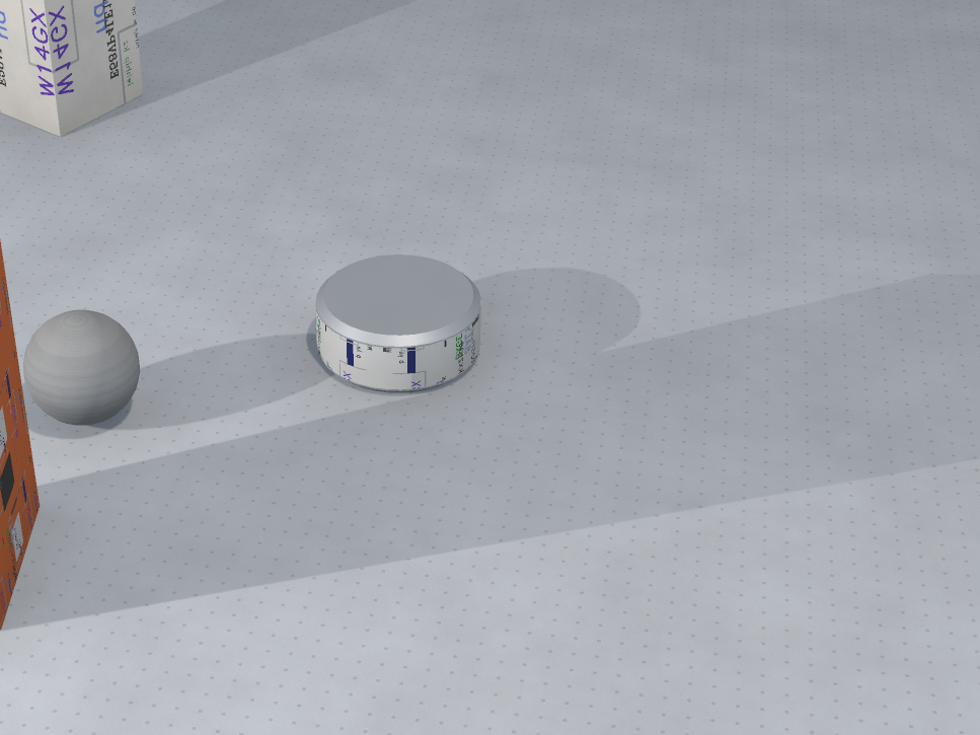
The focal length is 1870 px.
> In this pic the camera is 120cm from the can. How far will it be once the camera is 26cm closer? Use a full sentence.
That would be 94cm.
